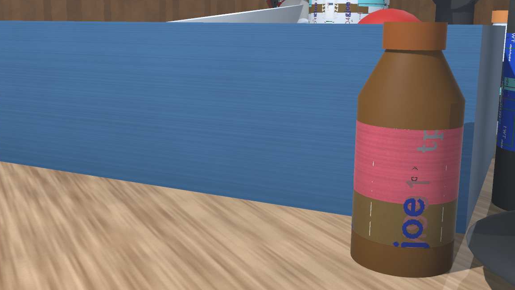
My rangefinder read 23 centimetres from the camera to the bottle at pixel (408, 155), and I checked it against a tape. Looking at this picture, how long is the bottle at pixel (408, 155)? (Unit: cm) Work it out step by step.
Distance from the camera = 23.0 cm (your figure)
Edge pixels: (401, 276), (415, 21)
Size in the image = √((415 − 401)² + (276 − 21)²) = 255 px
Focal length ≈ 590 px
Real size = distance from the camera × size in the image ÷ focal length = 23.0 × 255 ÷ 590 = 9.9 cm
